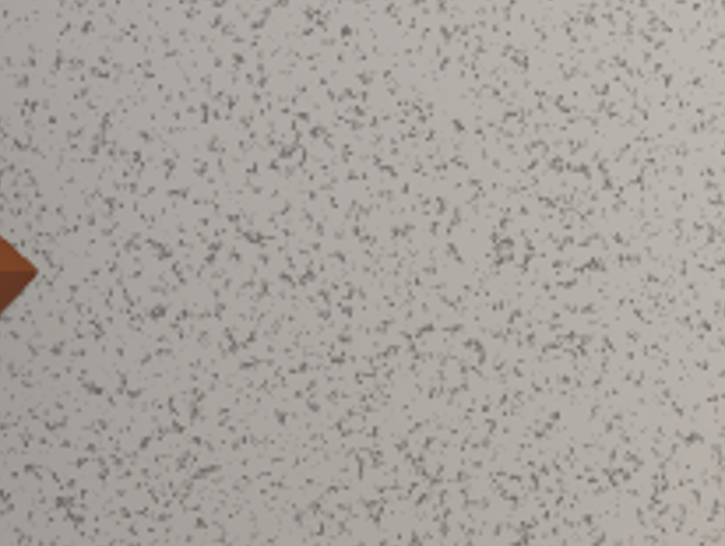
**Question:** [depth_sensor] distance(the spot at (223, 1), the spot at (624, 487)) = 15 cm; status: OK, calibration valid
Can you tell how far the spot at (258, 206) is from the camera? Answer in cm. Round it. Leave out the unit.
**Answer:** 27

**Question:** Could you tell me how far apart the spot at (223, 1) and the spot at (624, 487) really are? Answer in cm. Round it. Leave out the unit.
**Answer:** 15

